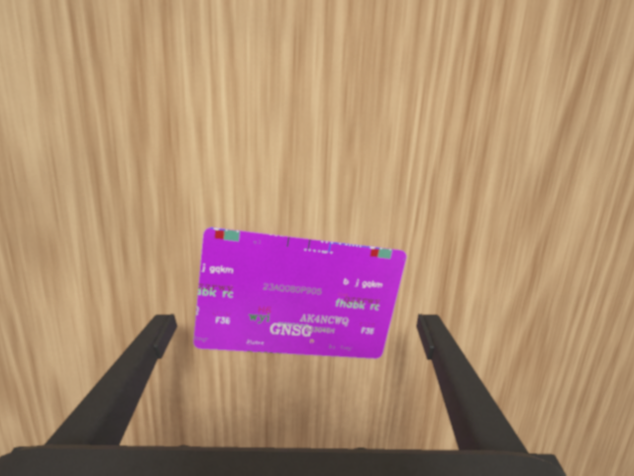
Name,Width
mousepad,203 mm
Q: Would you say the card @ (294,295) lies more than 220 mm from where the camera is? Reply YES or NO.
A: NO
